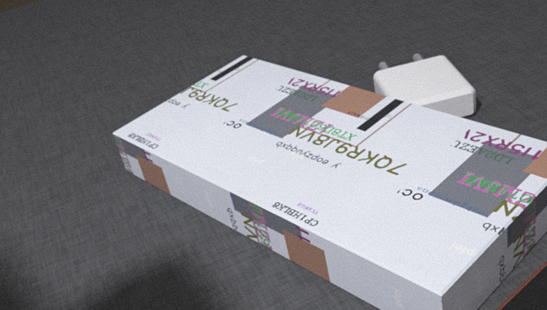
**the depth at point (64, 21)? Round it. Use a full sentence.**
Seen from the camera, point (64, 21) lies at a depth of 55 cm.

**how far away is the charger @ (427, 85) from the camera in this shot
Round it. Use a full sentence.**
The charger @ (427, 85) sits 33 cm from the camera.

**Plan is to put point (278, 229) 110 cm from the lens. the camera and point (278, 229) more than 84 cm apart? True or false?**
False.

